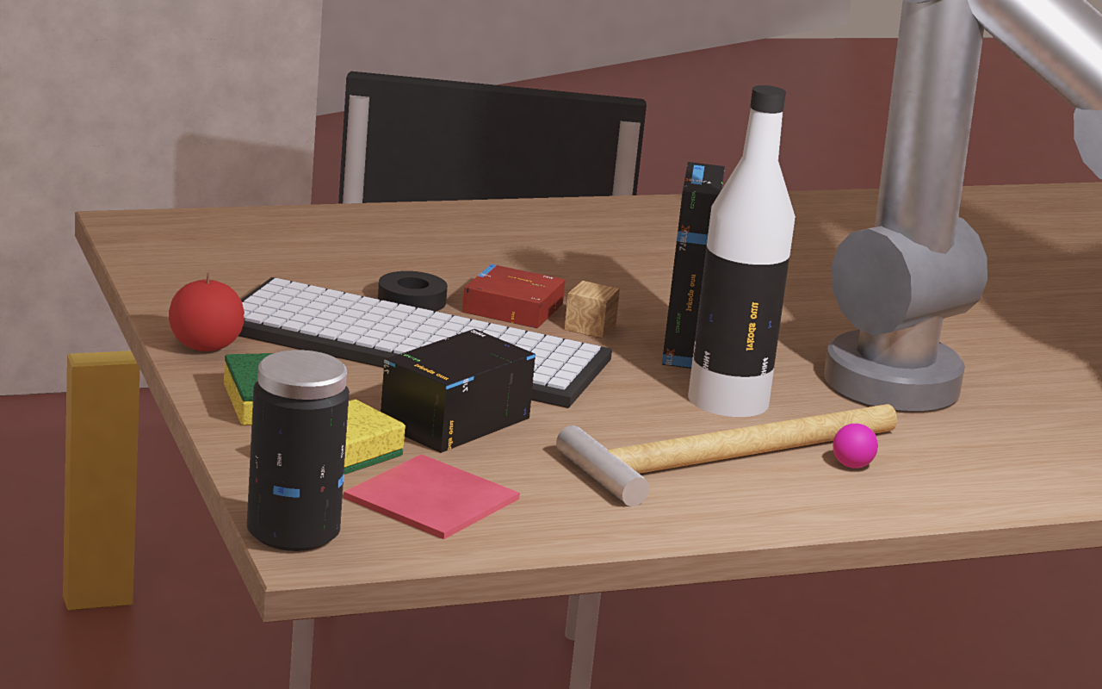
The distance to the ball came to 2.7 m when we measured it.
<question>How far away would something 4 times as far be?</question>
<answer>10.8 m.</answer>
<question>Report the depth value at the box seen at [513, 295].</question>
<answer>3 m.</answer>
